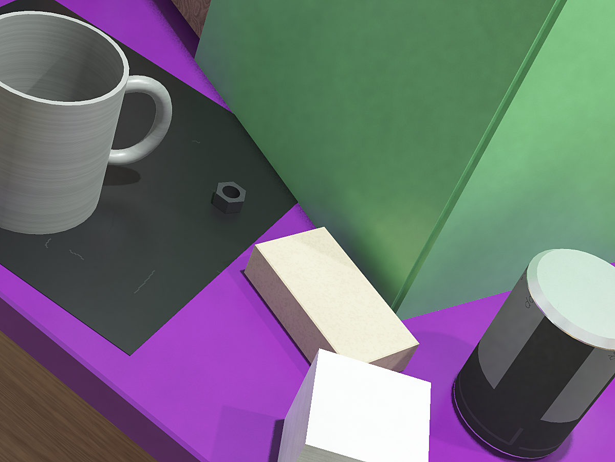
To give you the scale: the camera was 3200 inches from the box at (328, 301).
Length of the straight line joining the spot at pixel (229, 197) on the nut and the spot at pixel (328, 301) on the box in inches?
Roughly 4.8 inches.
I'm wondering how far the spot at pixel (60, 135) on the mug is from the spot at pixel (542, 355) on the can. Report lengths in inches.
Roughly 11.4 inches.
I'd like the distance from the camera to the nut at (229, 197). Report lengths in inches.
Roughly 27.8 inches.
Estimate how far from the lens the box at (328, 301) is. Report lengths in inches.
It looks closer to 24.6 inches, so I'd double-check that 3200 inches.
